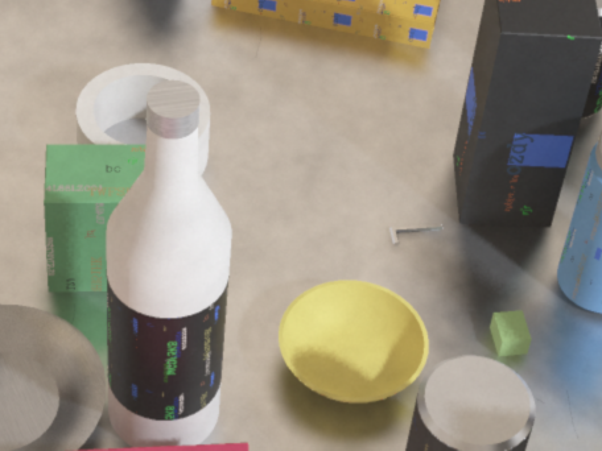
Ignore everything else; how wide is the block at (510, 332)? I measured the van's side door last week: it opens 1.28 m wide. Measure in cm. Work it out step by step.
Depth: about 122.6 cm
Edge pixels: (494, 337), (527, 328)
Span in the image = sqrt((527 - 494)^2 + (337 - 328)^2) = 34 px
Focal length: about 1720 px
Real span = depth * span in the image / focal length = 122.6 * 34 / 1720 = 2.4 cm
